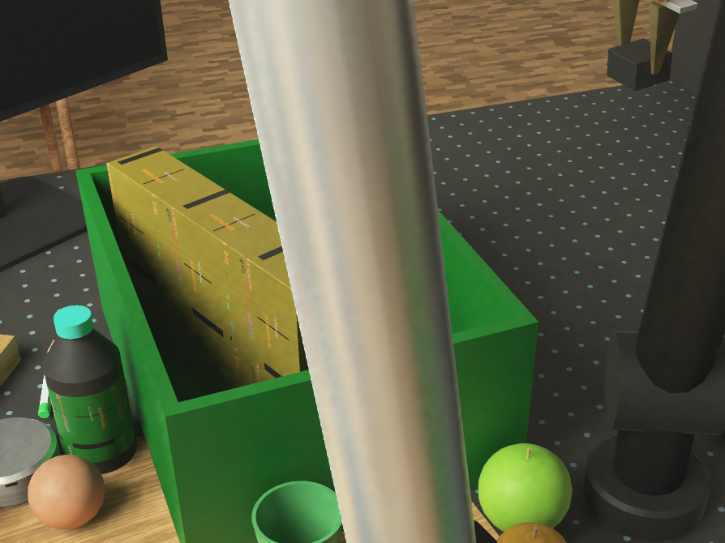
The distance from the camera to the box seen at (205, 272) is 92.8 cm.
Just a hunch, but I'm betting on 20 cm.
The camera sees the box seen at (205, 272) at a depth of 92.8 cm.
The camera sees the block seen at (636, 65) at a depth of 101 cm.
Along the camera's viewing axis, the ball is 84.2 cm out.
